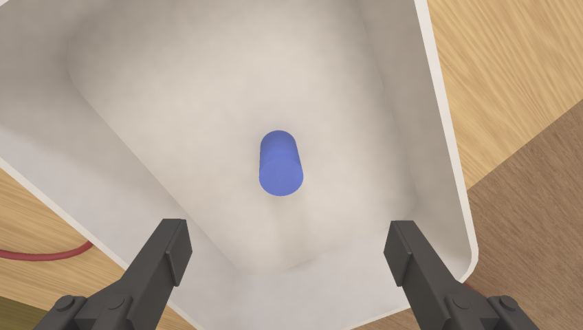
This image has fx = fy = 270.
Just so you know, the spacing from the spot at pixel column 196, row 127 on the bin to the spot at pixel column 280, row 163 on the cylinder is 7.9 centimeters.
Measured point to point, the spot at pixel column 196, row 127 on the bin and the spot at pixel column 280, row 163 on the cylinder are 7.9 centimeters apart.
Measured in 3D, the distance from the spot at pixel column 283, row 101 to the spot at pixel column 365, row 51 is 6.8 centimeters.
